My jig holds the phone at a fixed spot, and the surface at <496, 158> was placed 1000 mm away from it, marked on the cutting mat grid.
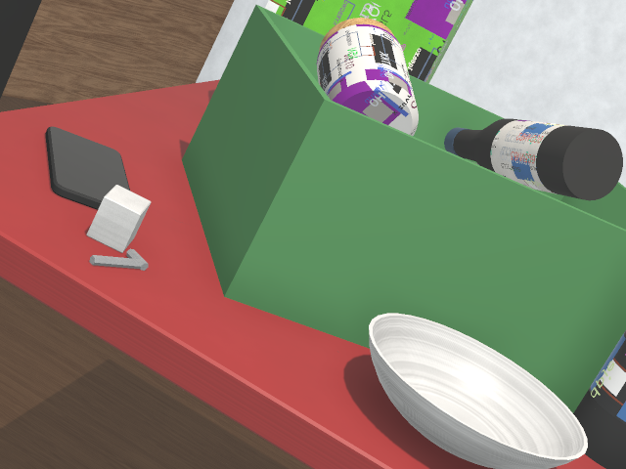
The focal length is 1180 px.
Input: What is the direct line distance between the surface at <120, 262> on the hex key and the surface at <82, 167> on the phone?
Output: 152 mm.
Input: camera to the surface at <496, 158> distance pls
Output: 1000 mm.
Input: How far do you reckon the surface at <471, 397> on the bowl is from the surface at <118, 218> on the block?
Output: 287 mm.
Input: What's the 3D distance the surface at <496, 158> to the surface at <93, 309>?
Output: 402 mm.
